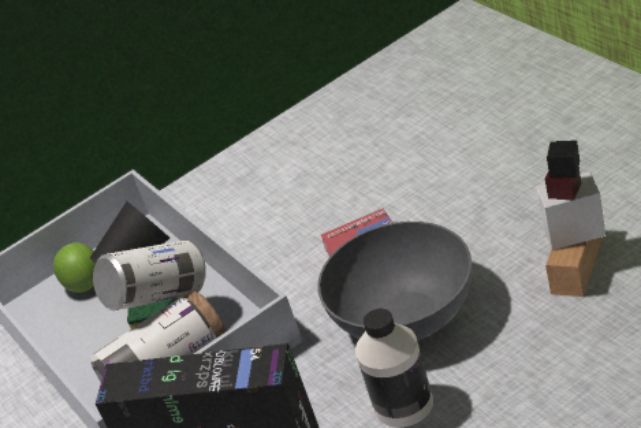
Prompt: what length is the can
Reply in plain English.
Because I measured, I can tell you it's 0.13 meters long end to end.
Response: The longest visible dimension of the can is 0.13 meters.

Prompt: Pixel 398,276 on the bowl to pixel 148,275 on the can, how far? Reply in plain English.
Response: The vector from pixel 398,276 on the bowl to pixel 148,275 on the can has a length of 0.3 meters.

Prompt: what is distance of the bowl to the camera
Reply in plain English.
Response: Measured from the camera, the bowl is 1.57 meters away.

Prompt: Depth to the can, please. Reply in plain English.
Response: The camera is separated from the can by 1.51 meters.

